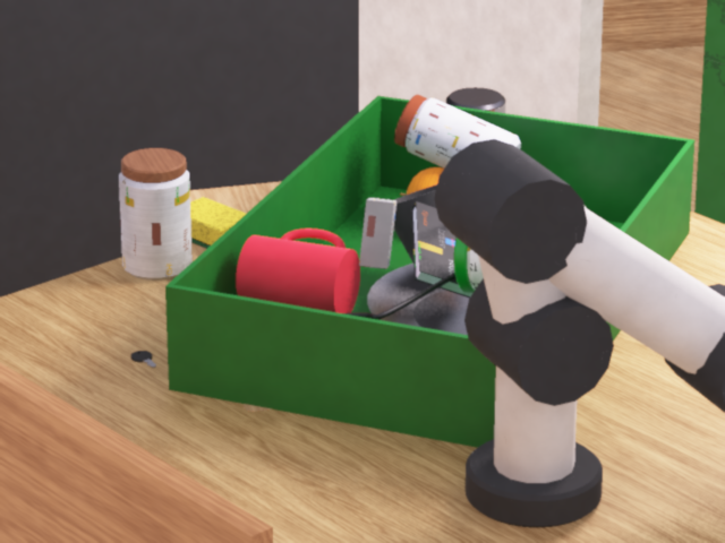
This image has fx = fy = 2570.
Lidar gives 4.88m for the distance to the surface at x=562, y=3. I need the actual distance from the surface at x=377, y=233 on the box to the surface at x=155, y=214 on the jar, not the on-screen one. Around 0.29m.
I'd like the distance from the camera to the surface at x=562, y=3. 4.88m.
